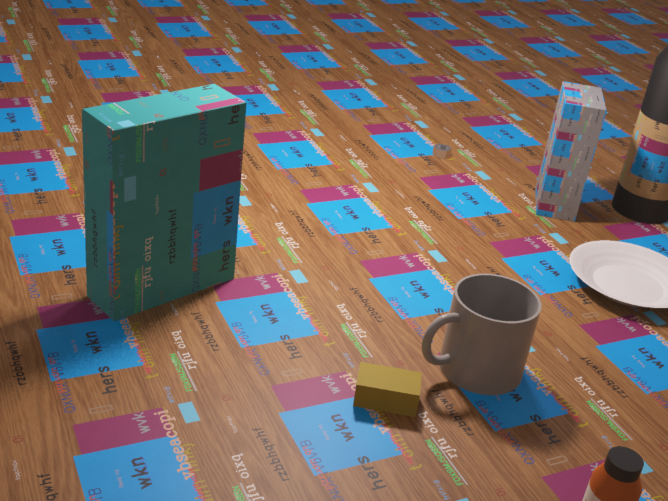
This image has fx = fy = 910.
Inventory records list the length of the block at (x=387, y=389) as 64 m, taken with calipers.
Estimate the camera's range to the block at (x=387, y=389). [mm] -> About 909 mm from the camera.
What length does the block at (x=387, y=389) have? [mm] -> I think there's been a mix-up: it looks like 64 mm, not 64 m.
